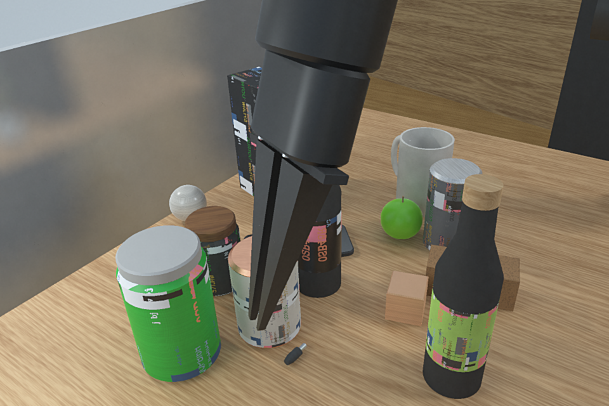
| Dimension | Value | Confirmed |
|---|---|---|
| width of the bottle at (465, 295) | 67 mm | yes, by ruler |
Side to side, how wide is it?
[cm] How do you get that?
True span = 6.7 cm (from the question)
So the width is 6.7 cm.
